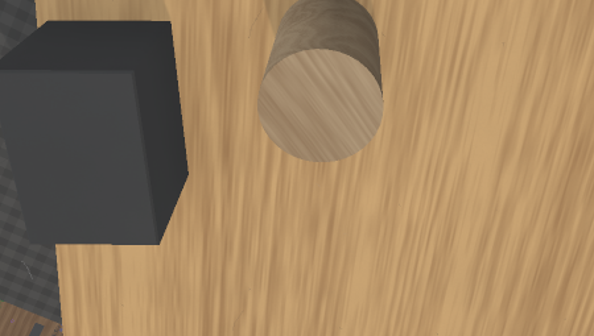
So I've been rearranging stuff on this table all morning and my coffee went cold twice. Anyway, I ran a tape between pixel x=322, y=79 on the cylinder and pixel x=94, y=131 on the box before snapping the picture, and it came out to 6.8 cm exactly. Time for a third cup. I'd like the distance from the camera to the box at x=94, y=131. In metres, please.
0.203 m from the camera.

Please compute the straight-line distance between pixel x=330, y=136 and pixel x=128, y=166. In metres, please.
I get 0.061 m.

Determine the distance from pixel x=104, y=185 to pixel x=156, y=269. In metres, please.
I get 0.078 m.

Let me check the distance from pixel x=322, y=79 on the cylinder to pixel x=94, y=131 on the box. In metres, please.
Based on your figure, 0.068 m.

